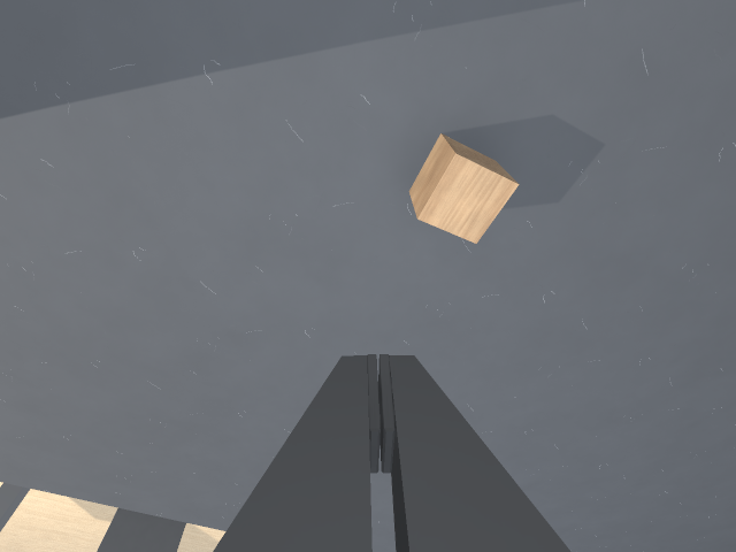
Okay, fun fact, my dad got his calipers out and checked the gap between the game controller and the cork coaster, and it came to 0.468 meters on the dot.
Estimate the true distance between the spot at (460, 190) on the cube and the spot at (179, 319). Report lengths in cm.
32.2 cm
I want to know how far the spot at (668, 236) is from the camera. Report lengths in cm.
34.7 cm
